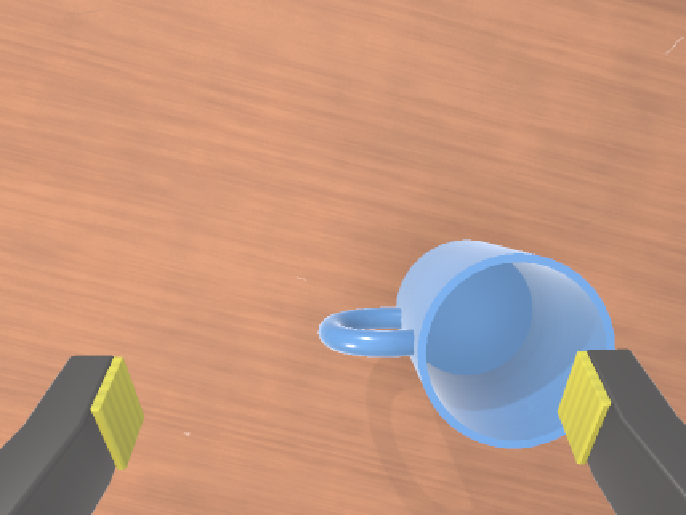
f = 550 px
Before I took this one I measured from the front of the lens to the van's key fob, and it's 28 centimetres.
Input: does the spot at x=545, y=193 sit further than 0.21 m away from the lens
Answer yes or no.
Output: yes
